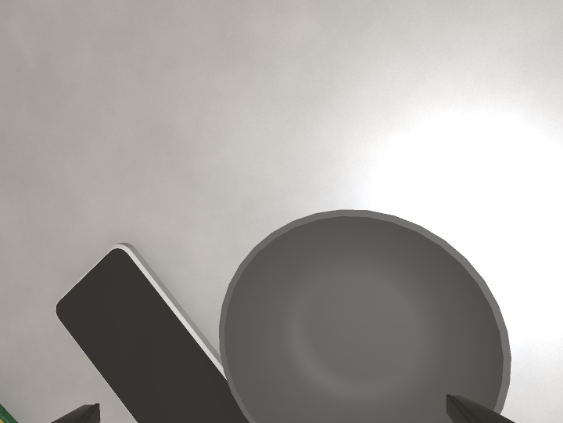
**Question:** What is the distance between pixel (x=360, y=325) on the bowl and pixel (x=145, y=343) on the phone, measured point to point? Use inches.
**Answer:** Roughly 4.9 inches

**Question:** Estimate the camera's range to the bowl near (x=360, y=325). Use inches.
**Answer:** Roughly 9.7 inches

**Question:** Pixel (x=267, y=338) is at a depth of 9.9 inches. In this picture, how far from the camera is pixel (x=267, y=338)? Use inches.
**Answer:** 9.9 inches

